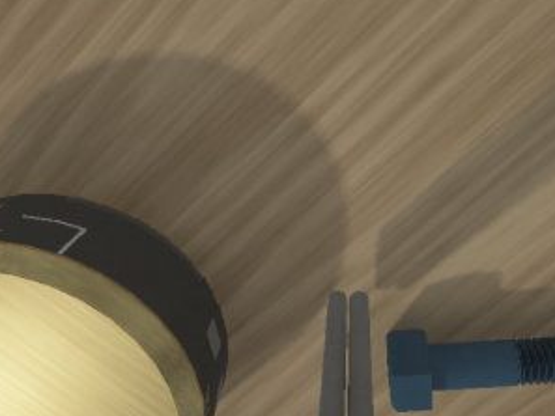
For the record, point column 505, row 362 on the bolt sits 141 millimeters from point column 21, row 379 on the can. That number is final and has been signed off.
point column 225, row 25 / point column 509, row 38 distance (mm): 84
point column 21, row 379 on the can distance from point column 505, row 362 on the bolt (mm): 141
